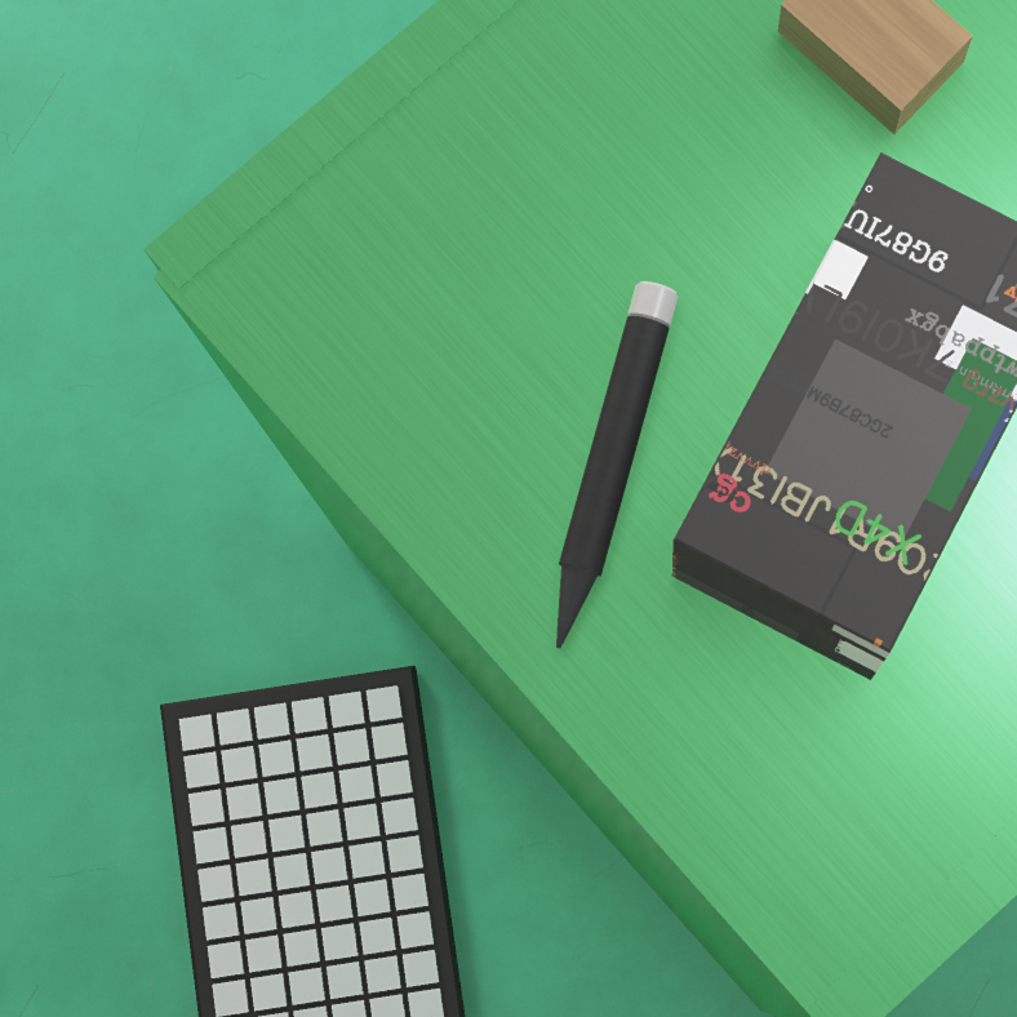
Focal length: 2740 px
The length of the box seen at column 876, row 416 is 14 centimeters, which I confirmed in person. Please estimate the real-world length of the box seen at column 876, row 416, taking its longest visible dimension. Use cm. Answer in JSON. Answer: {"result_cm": 14}
